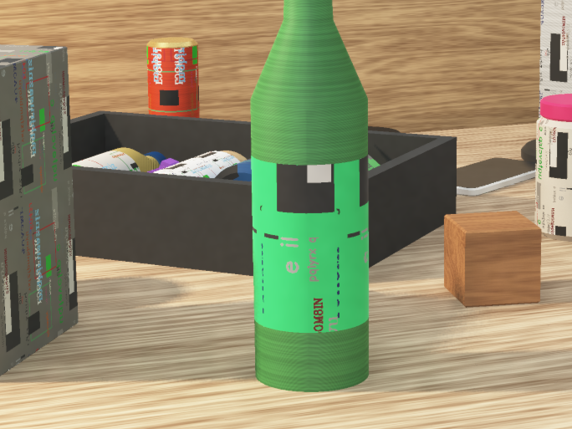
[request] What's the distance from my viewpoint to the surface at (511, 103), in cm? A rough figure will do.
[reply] 213
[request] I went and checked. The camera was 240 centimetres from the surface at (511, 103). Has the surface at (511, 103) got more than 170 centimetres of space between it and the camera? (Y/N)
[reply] Y
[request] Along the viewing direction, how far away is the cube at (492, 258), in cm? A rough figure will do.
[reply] 151
